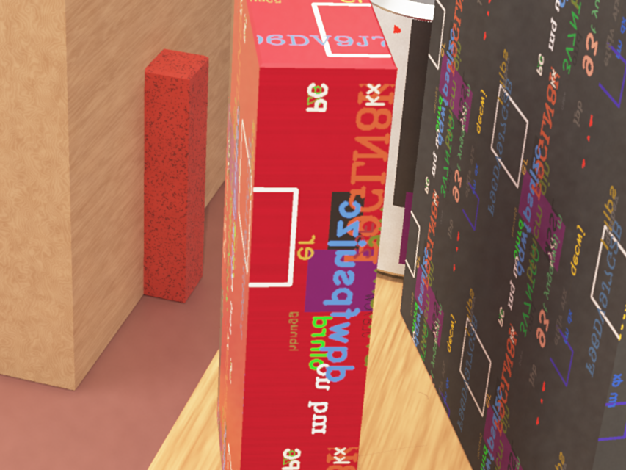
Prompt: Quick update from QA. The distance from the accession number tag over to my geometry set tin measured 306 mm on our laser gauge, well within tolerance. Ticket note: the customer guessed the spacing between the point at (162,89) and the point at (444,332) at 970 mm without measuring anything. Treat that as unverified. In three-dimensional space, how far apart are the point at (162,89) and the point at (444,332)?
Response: 1336 mm.

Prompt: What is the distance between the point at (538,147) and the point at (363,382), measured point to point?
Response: 87 mm.

